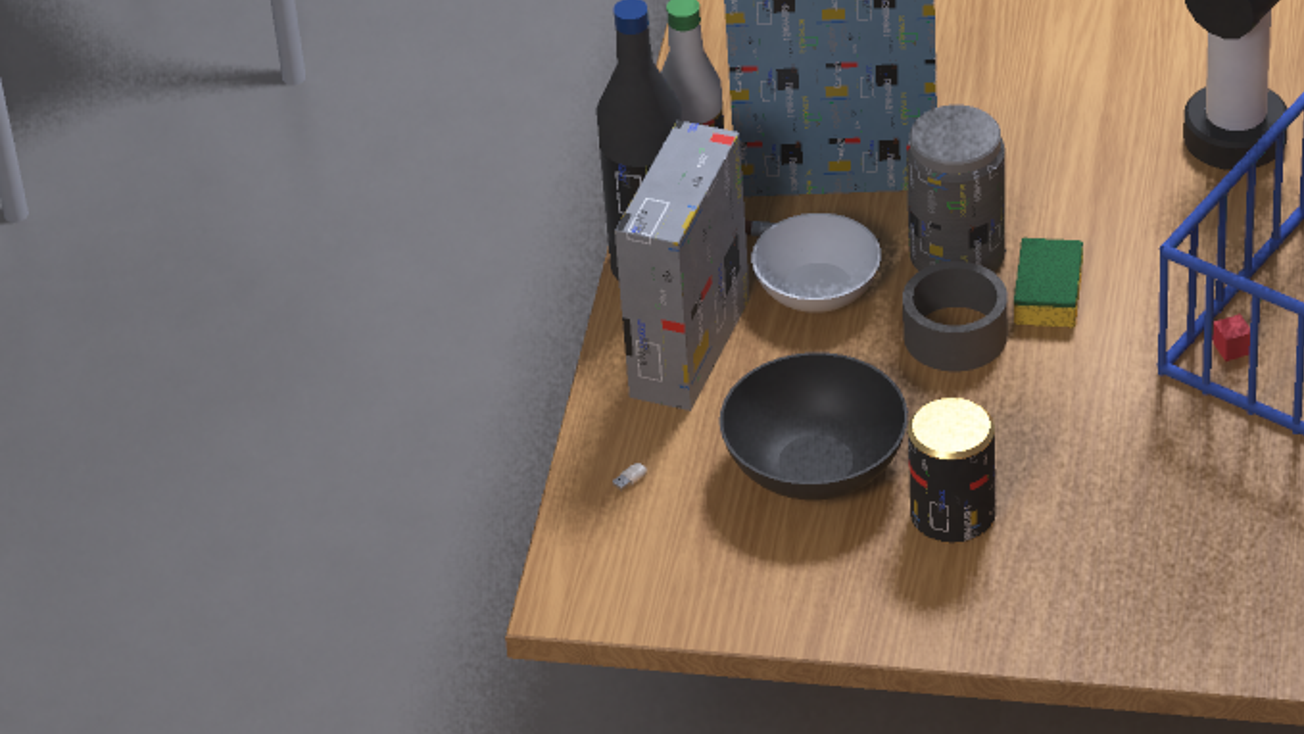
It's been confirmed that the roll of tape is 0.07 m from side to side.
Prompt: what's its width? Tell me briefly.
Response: The physical width of the roll of tape comes out to 0.07 m.

